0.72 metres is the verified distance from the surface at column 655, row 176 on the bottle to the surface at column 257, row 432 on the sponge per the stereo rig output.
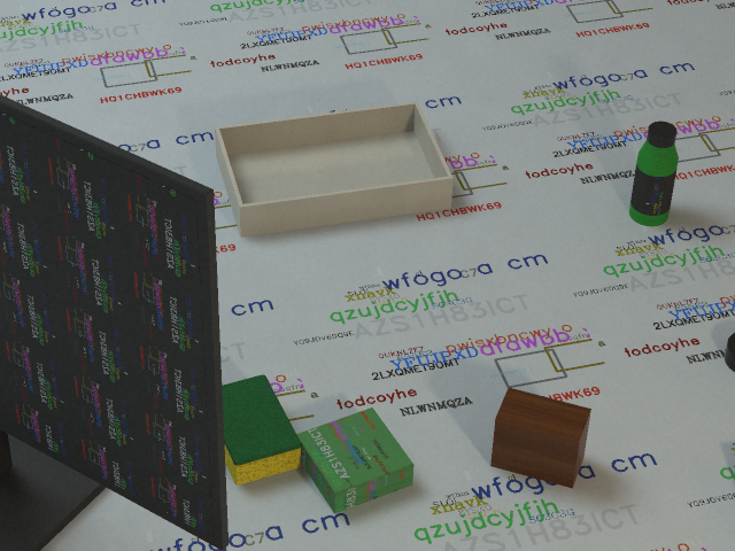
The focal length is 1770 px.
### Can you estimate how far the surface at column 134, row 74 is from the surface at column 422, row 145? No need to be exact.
0.49 metres

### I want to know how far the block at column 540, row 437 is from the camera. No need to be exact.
The depth is 2.15 metres.

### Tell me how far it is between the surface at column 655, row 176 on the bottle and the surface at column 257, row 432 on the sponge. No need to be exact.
I get 0.72 metres.

